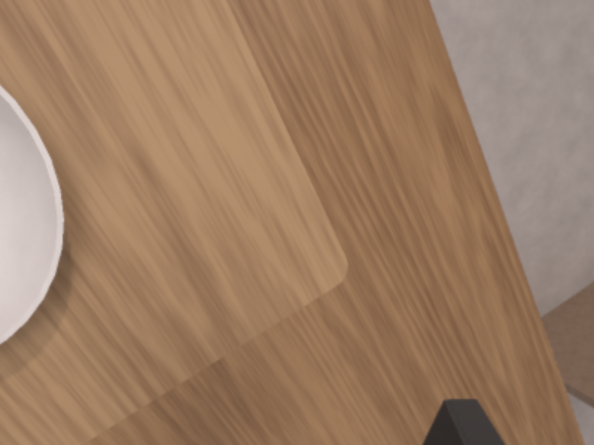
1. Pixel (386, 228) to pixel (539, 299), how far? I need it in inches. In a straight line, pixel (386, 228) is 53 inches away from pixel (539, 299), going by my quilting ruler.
53 inches
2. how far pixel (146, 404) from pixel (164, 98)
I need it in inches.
approx. 6.8 inches
